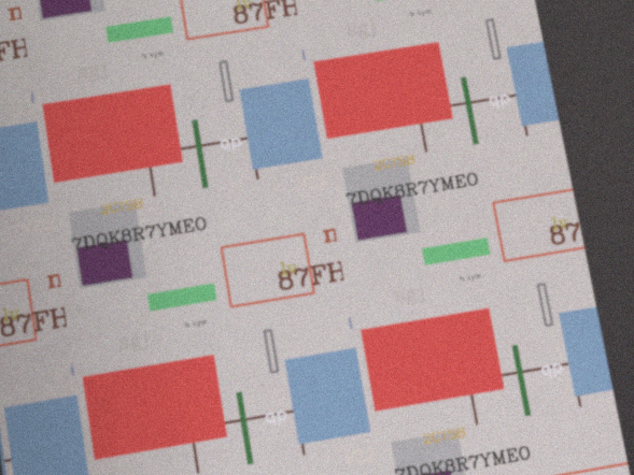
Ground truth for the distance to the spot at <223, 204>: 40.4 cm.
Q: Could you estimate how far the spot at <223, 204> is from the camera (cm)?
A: 40.4
